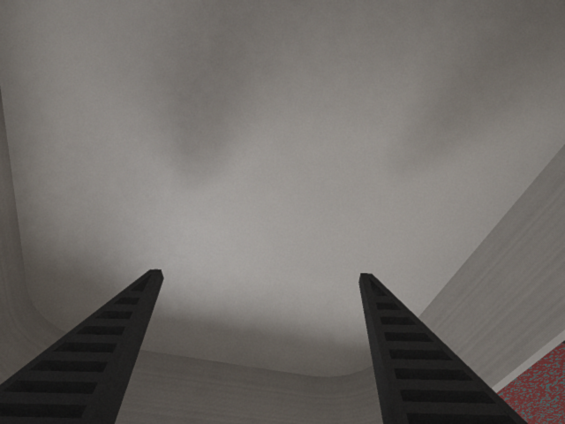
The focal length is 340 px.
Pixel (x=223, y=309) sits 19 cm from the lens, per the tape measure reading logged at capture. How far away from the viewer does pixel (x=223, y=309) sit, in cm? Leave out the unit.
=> 19
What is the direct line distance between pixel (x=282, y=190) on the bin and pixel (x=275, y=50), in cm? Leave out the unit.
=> 6
